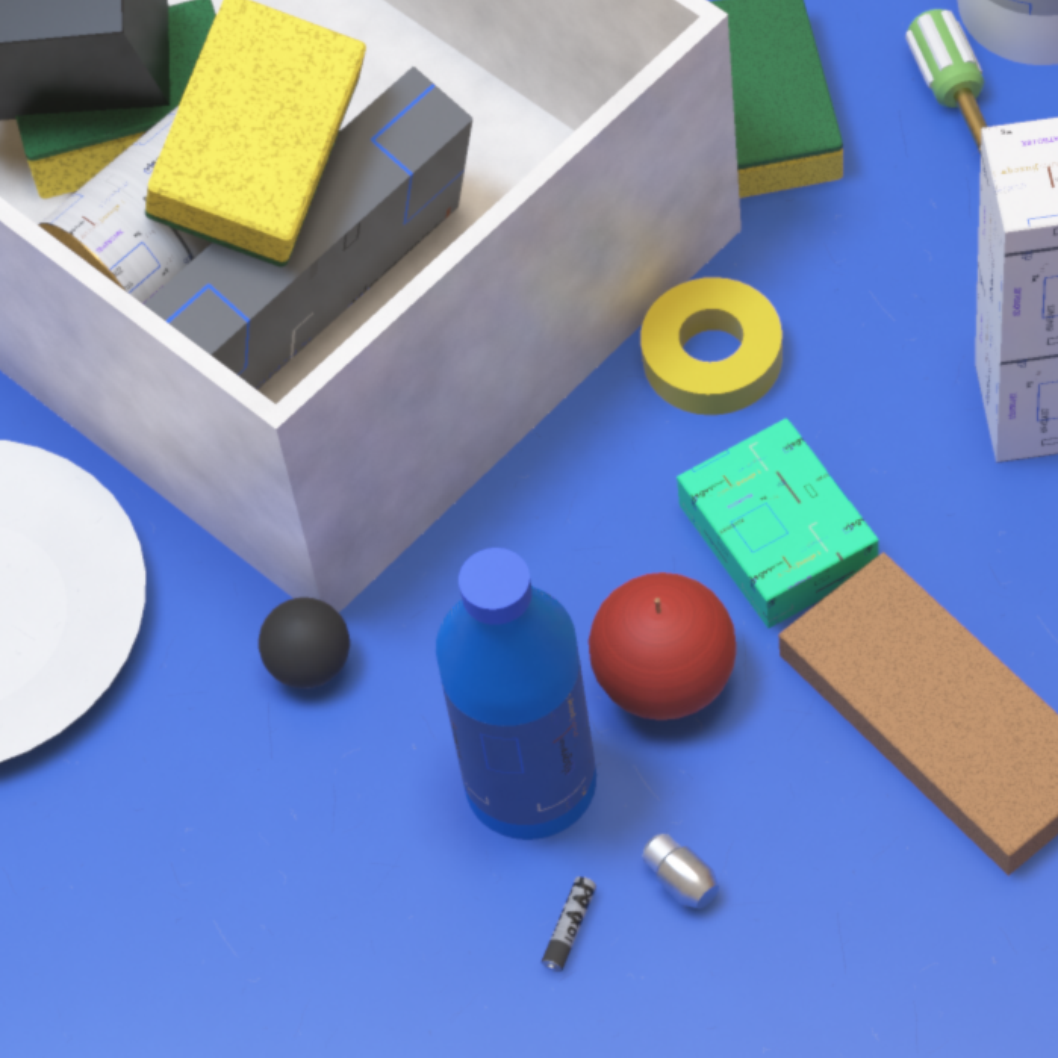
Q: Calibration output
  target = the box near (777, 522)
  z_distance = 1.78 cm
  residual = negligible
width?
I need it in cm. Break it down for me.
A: 1.78 cm can't be right, so I'll go by the picture.
Distance from the camera ≈ 178.0 cm
Edges: (718, 560), (831, 479)
Span in pixels = √((831 - 718)² + (560 - 479)²) = 139 px
Focal length ≈ 3760 px
Actual span = distance from the camera · span in pixels / focal length = 178.0 · 139 / 3760 = 6.6 cm
